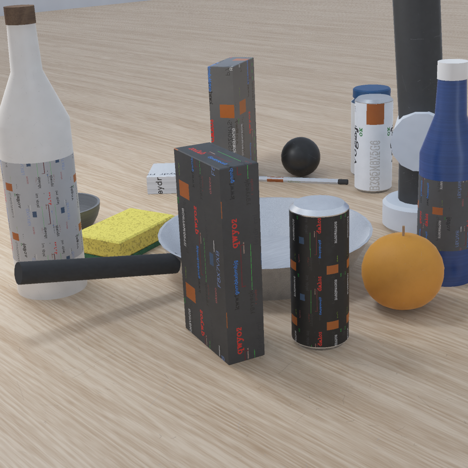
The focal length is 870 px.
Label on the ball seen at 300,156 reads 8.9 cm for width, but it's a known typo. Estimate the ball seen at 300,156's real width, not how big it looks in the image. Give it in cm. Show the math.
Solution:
Depth ≈ 130.9 cm
Opposite edges: (281, 156), (320, 156)
Size in pixels = 320 - 281 = 39 px
Real size = depth × size in pixels / focal length = 130.9 × 39 / 870 = 5.9 cm
